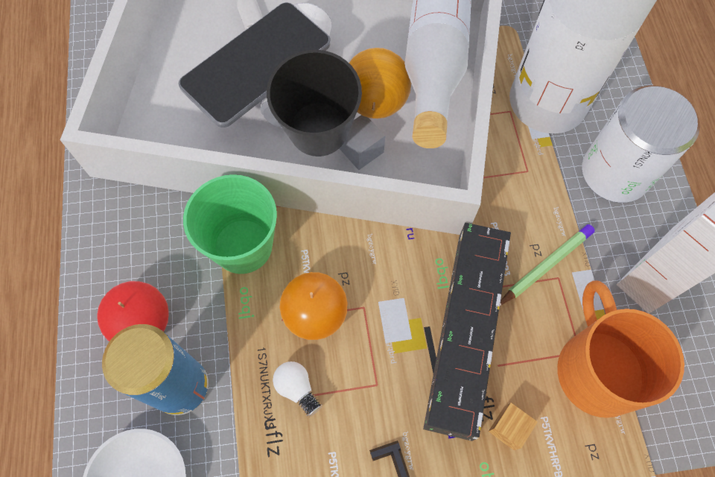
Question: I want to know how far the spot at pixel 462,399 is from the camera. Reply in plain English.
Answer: Relative to the camera, the spot at pixel 462,399 sits at a depth of 0.558 meters.

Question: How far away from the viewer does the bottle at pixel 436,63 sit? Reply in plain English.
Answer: Measured from the camera, the bottle at pixel 436,63 is 0.586 meters away.

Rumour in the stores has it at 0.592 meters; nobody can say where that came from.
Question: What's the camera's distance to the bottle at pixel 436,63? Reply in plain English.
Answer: The camera sees the bottle at pixel 436,63 at a depth of 0.586 meters.

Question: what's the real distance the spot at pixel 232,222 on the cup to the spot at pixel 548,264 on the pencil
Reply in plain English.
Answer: The distance from the spot at pixel 232,222 on the cup to the spot at pixel 548,264 on the pencil is 0.32 meters.

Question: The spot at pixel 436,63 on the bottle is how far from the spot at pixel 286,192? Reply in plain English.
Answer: The segment joining the spot at pixel 436,63 on the bottle and the spot at pixel 286,192 has a length of 0.188 meters.

